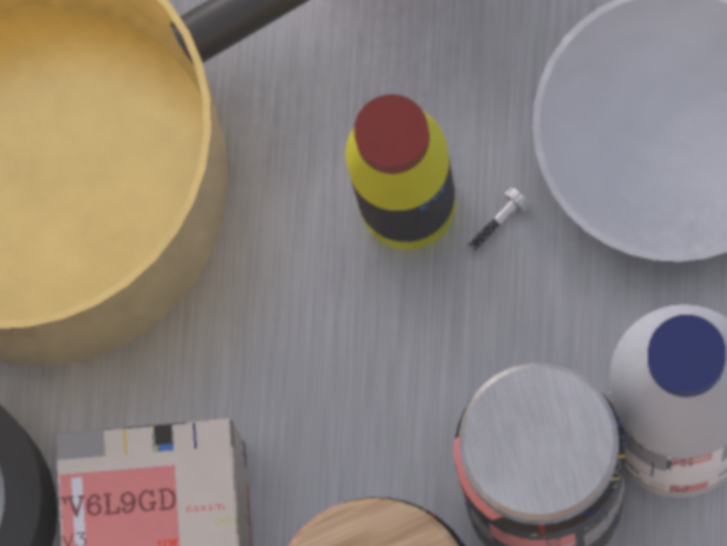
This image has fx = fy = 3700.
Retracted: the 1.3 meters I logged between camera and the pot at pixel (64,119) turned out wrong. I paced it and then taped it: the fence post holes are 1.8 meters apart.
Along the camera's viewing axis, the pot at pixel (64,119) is 1.6 meters out.
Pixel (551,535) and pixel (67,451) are 0.2 meters apart.
